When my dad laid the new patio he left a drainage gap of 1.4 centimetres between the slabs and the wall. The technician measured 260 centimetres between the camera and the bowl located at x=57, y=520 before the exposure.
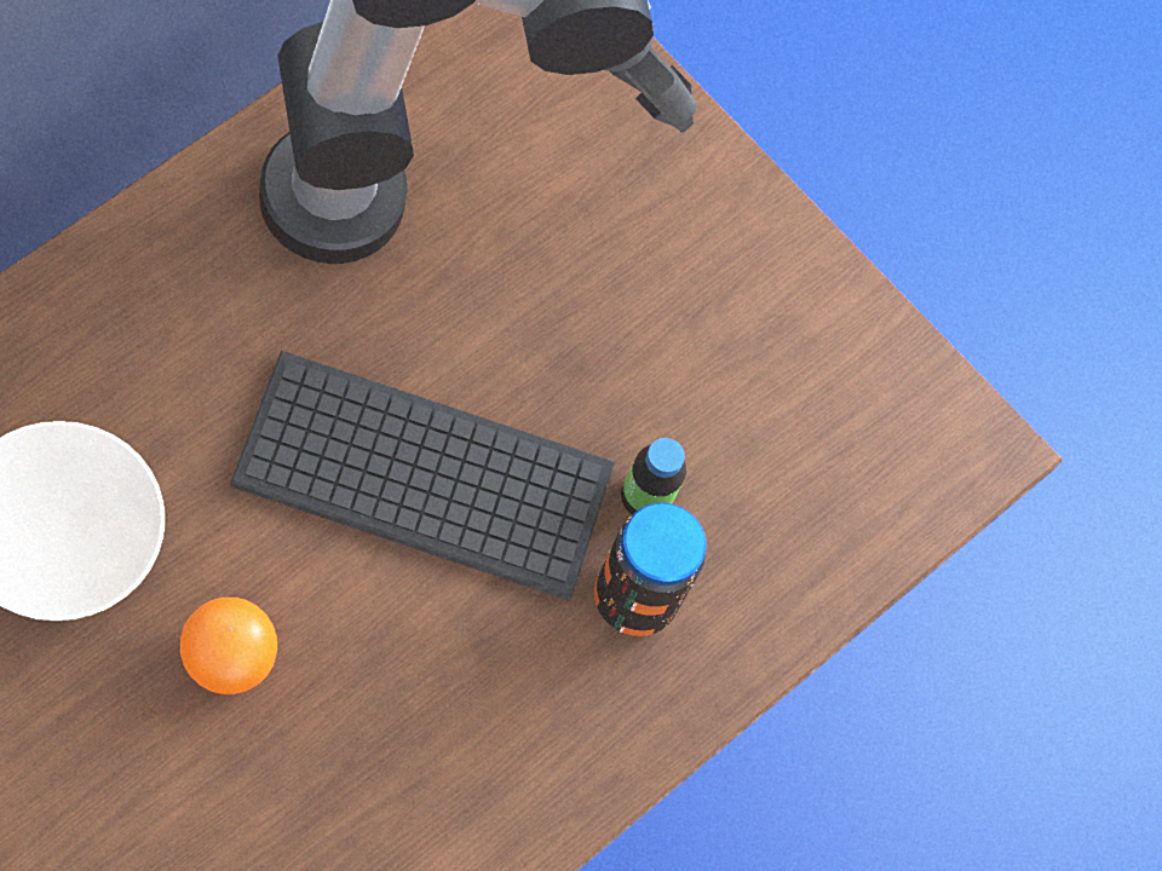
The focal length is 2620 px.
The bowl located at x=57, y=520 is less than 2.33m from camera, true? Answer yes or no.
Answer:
No.
